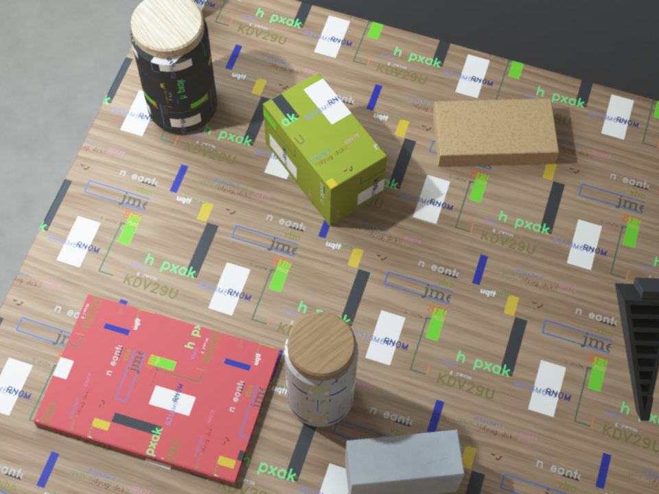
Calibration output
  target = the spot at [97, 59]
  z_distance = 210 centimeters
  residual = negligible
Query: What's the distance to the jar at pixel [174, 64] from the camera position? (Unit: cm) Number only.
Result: 110.4
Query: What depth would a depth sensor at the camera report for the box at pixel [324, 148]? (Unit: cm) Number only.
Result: 112.6
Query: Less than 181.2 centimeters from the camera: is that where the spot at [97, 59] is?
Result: no
